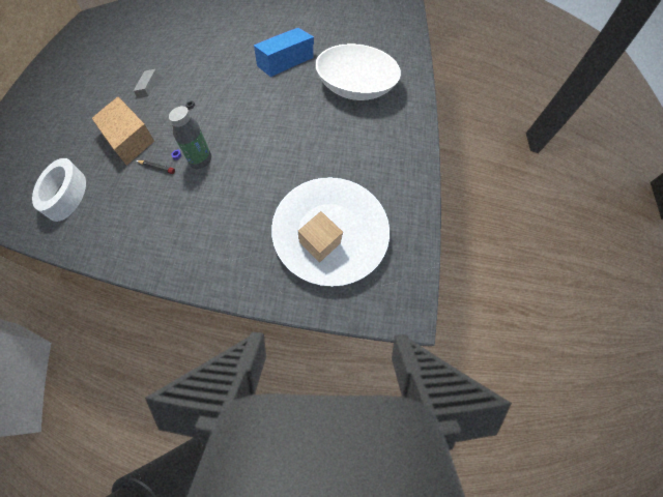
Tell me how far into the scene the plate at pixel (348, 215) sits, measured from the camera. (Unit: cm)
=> 45.5 centimetres
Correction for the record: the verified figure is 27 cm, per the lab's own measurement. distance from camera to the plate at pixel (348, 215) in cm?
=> 27 centimetres
